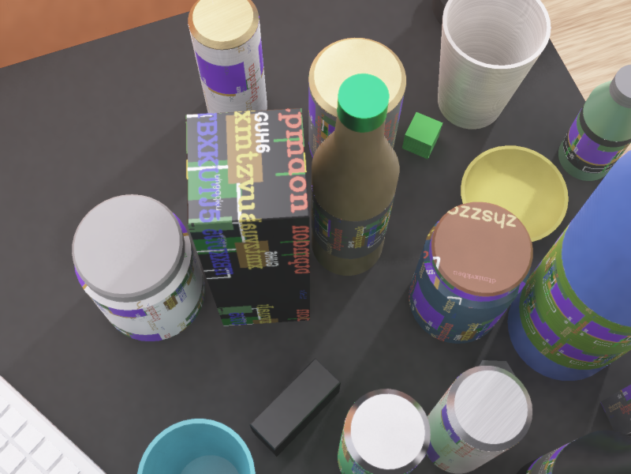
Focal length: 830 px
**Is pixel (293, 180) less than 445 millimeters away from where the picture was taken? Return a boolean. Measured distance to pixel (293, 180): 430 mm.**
true

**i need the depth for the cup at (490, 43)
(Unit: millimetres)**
638 millimeters

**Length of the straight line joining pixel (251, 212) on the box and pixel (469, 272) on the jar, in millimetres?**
151 millimeters

